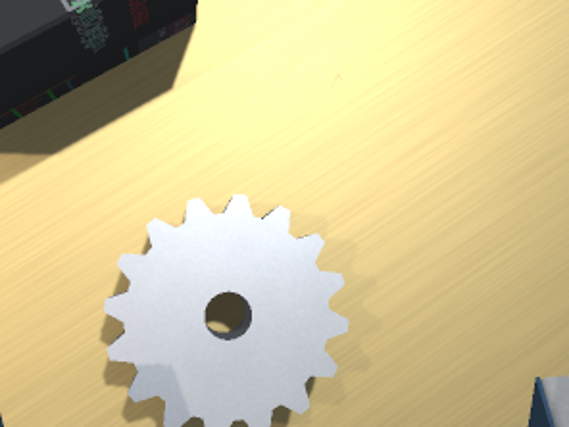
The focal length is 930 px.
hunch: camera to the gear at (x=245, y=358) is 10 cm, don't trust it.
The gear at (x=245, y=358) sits 18.7 cm from the camera.
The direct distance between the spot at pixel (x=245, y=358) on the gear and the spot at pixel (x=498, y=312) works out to 6.5 cm.
